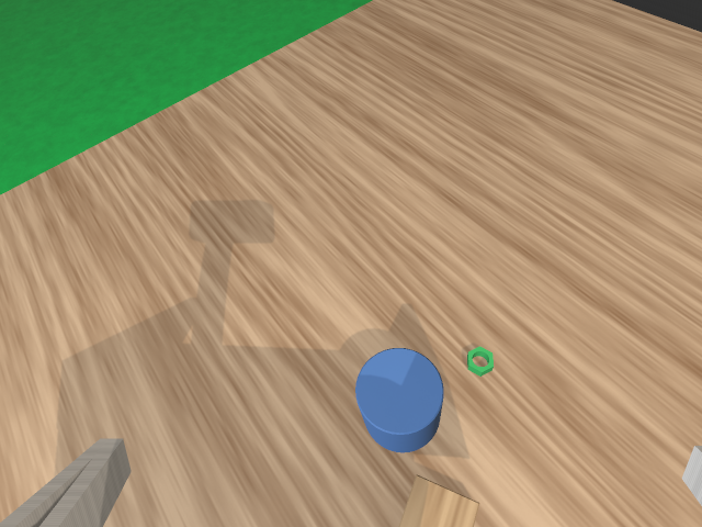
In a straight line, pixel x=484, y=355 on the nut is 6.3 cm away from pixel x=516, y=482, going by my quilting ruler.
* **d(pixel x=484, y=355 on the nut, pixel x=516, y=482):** 6.3 cm
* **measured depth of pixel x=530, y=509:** 20.5 cm
